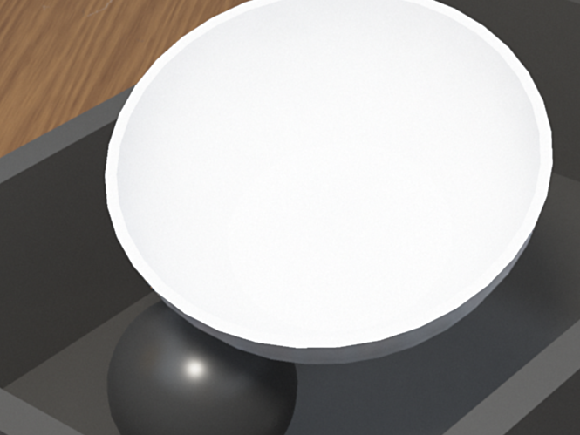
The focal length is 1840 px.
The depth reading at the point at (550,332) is 604 millimeters.
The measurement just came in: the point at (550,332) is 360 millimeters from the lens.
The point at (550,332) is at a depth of 360 millimeters.
